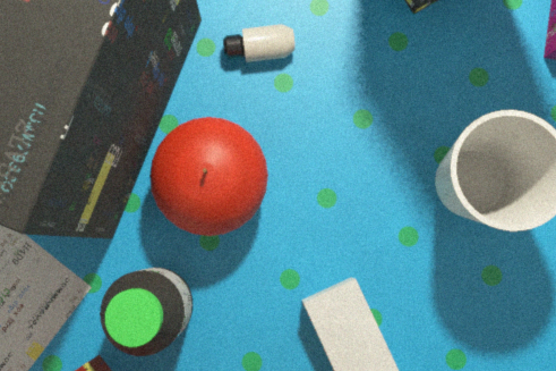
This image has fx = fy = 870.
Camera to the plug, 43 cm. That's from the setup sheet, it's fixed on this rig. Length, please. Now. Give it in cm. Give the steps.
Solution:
Distance from the camera = 43.0 cm, as given
Edges: (223, 47), (293, 39)
Size in the image = √((293 - 223)² + (47 - 39)²) = 70 px
Physical size = distance from the camera × size in the image / focal length = 43.0 × 70 / 870 = 3.5 cm
